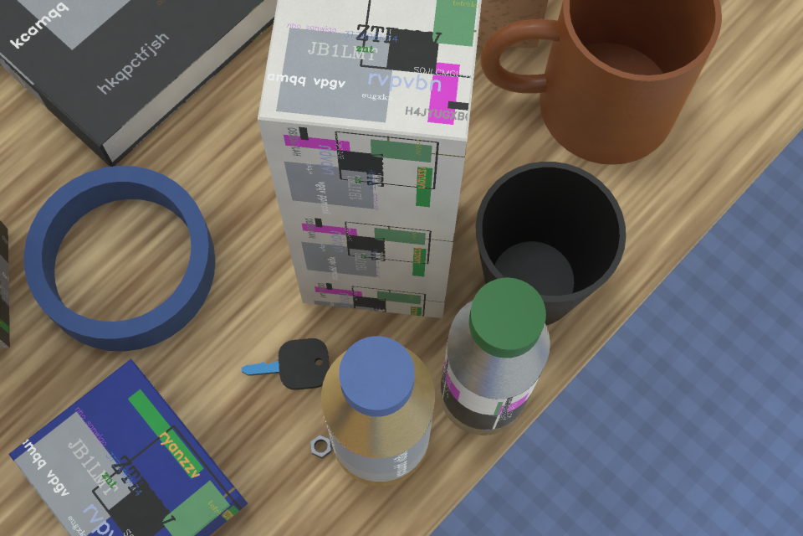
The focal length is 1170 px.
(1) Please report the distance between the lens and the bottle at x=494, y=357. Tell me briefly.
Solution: Looks like 47.7 cm.
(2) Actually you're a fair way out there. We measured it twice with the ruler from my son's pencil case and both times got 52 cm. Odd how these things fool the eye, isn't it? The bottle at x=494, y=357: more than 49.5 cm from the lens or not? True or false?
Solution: true
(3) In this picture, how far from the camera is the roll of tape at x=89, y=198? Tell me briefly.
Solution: Depth: 67.2 cm.
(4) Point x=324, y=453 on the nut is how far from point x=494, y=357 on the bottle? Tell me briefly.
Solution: Straight line: 15.4 cm.
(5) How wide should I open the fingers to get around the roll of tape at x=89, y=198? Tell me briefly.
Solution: 10.2 cm wide.
